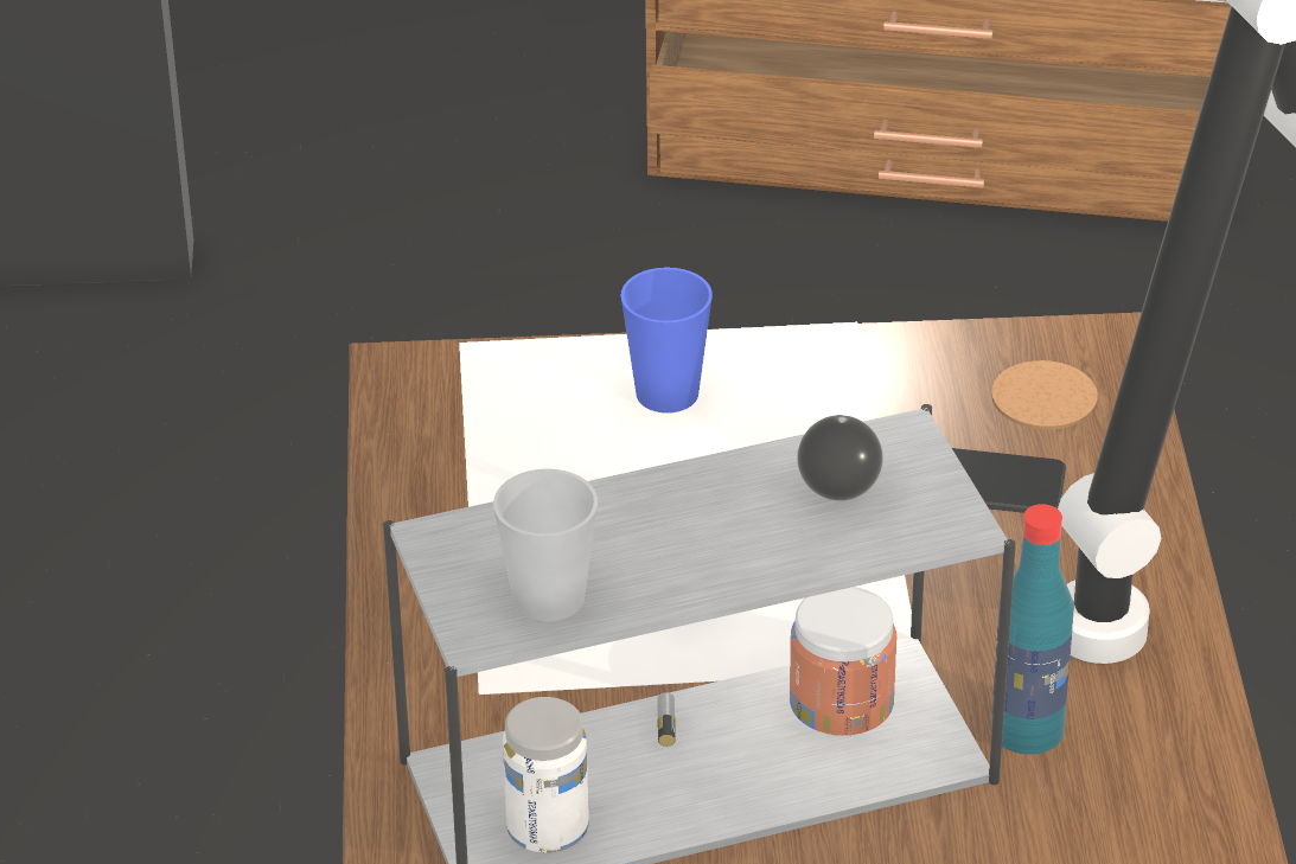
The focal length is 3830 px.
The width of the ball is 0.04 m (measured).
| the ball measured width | 0.04 m |
